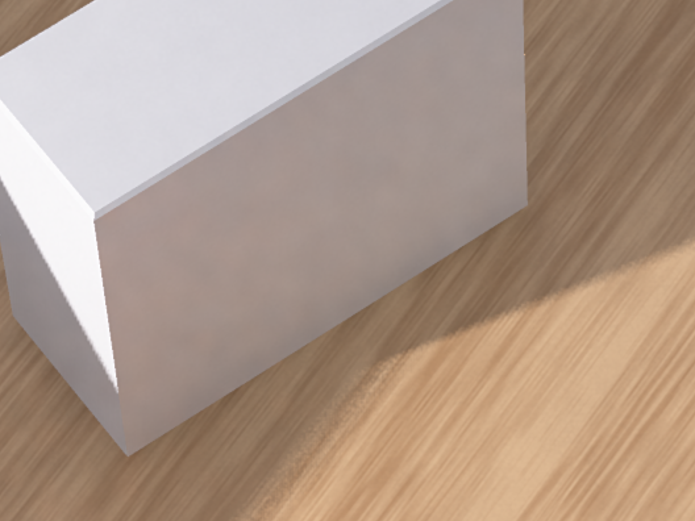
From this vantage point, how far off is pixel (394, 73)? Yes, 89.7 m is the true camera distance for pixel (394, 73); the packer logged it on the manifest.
About 89.7 cm, going by the photo. Is 89.7 m a typo?
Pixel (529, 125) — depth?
96.9 cm
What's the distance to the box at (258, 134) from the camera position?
88.4 cm
